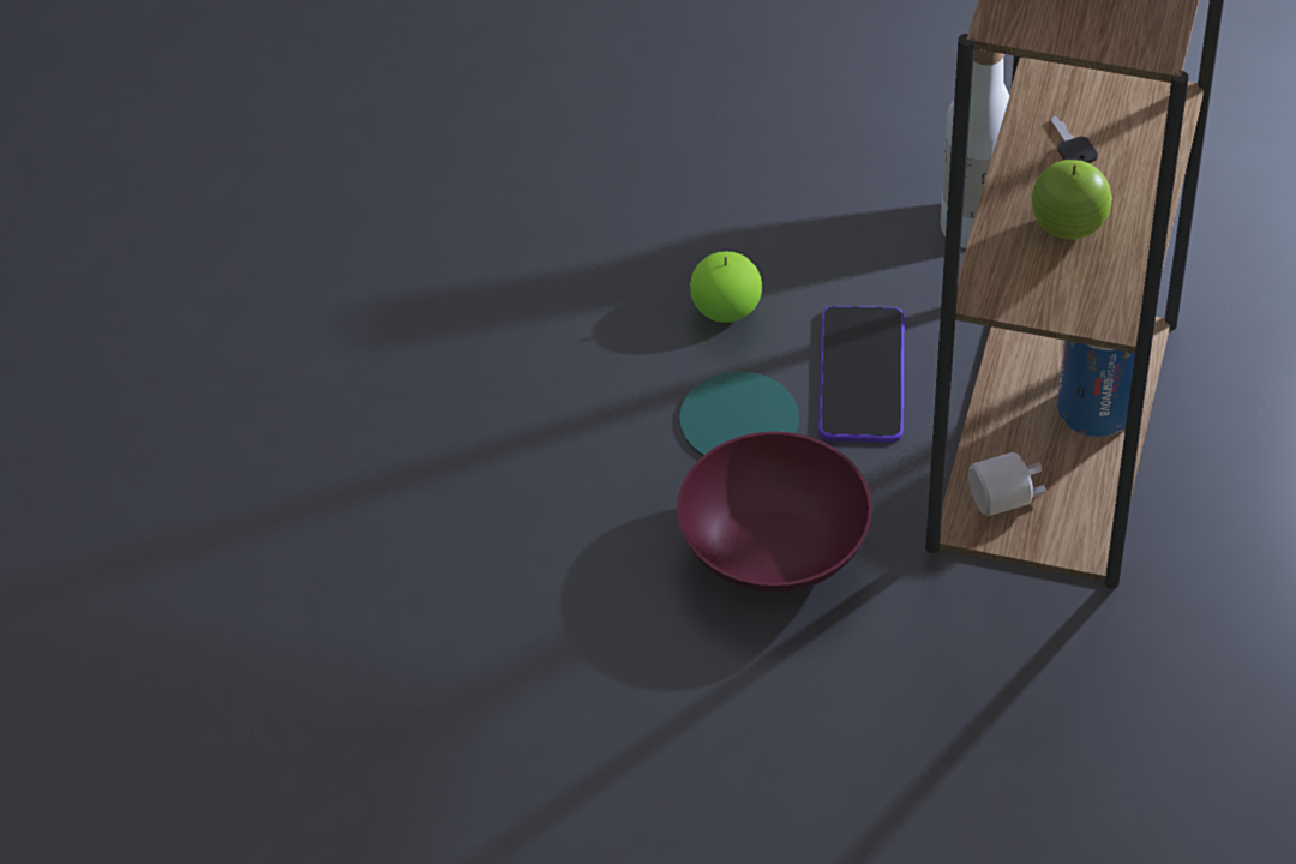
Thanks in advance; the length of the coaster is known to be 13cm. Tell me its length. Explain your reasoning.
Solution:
Physical size ≈ 13.0 cm (your figure)
So the length is 13.0 cm.
